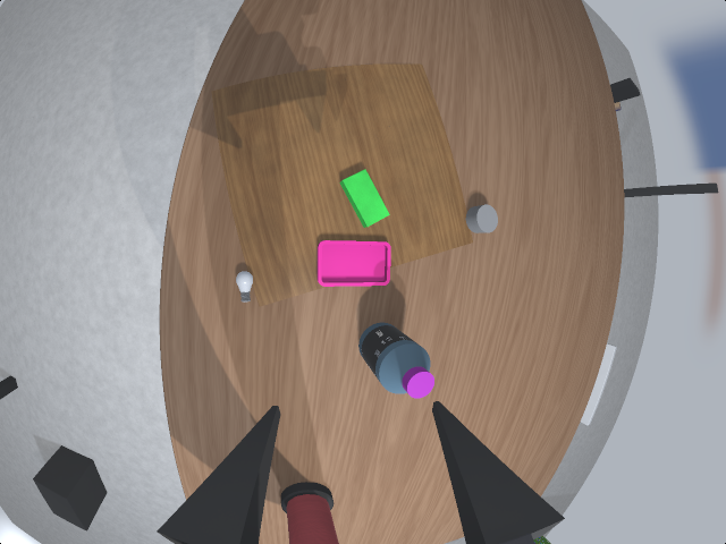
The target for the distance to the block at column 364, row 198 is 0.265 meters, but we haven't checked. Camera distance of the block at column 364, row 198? 0.33 meters
